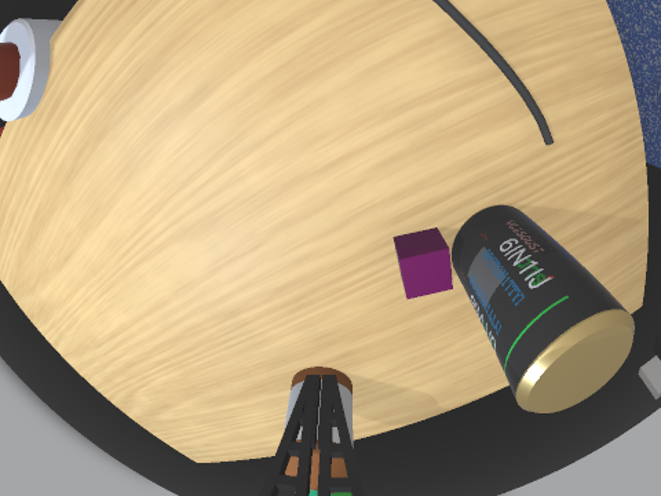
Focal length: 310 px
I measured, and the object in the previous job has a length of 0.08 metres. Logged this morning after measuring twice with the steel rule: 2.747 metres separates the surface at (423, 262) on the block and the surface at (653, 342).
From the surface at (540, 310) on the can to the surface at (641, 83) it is 0.583 metres.
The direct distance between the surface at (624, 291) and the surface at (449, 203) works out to 0.237 metres.
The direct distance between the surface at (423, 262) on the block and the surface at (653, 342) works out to 2.747 metres.
